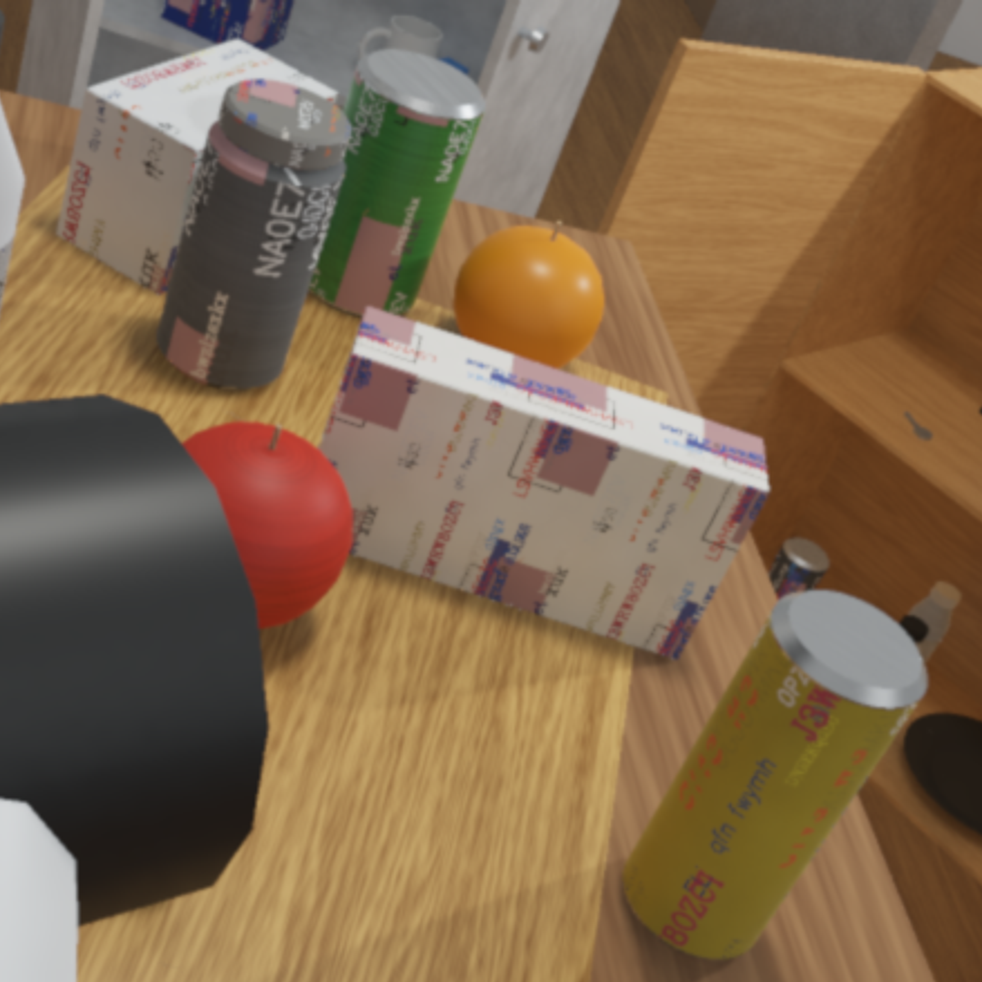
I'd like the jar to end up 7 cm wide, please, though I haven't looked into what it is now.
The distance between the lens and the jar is 72 cm.
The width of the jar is 6 cm.
